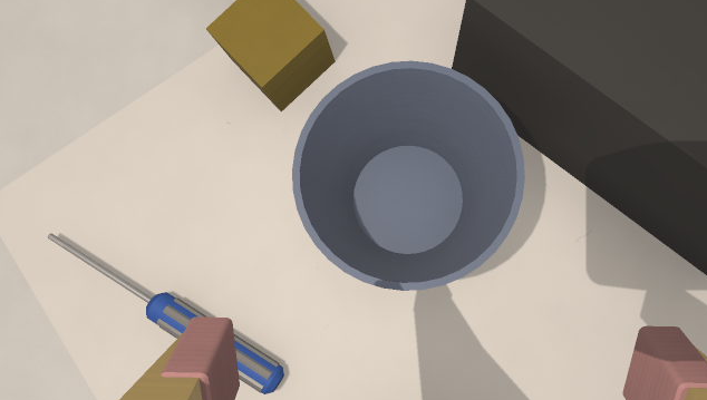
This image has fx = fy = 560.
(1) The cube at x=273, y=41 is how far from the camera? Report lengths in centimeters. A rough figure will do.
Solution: 27 centimetres.
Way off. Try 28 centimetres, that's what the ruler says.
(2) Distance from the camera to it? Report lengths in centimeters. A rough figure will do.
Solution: 28 centimetres.
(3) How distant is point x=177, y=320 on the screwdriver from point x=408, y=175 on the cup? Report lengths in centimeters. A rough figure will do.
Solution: 14 centimetres.
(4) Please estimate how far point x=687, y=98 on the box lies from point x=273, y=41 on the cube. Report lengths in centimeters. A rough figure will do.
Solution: 18 centimetres.
